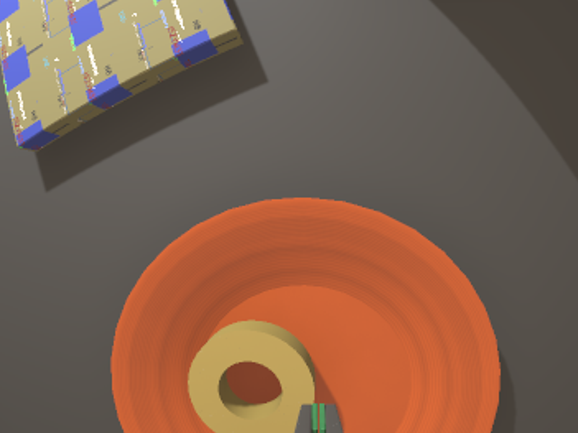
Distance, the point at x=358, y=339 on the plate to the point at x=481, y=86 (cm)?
15 cm
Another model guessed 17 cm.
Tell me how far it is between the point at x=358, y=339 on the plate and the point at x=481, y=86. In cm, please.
15 cm
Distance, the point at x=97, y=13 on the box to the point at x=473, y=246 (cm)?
24 cm
